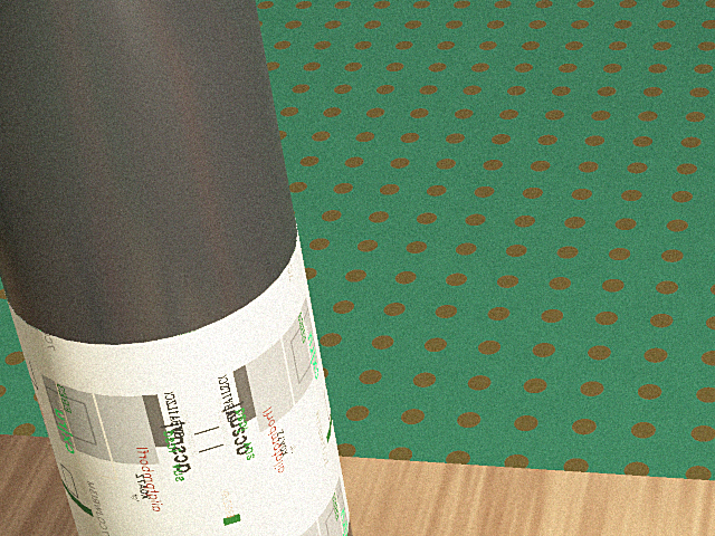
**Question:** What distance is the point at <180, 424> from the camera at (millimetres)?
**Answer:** I'd say 515 mm.

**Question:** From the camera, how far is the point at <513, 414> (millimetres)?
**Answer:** Somewhere near 1688 mm.

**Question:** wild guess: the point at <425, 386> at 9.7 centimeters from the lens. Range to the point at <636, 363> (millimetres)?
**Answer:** Depth: 1726 mm.

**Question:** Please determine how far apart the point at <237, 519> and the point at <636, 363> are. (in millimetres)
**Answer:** About 1224 mm apart.

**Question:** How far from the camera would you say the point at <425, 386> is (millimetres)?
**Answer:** Estimated at 1738 mm.

